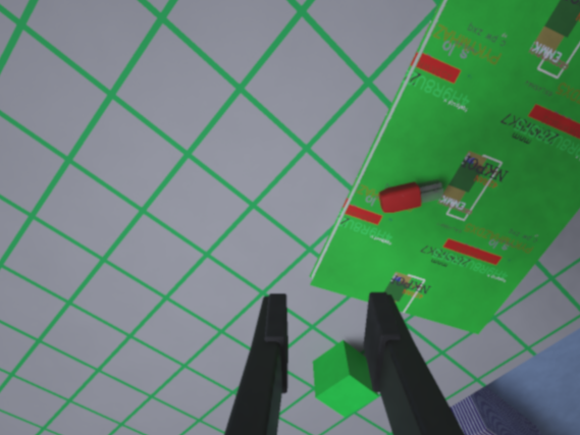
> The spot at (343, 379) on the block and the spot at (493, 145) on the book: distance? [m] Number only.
0.21
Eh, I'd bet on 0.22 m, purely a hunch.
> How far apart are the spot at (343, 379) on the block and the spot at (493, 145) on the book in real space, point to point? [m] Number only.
0.21
